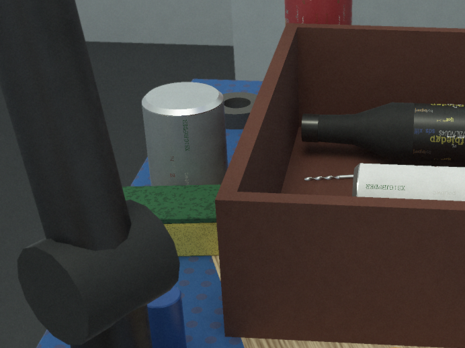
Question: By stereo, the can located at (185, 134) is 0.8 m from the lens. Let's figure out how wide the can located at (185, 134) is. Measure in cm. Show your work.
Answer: Depth ≈ 80.0 cm (as stated)
Edge pixels: (146, 137), (225, 132)
Size in the image = √((225 - 146)² + (137 - 132)²) = 79 px
Focal length ≈ 880 px
Actual size = depth × size in the image / focal length = 80.0 × 79 / 880 = 7.2 cm
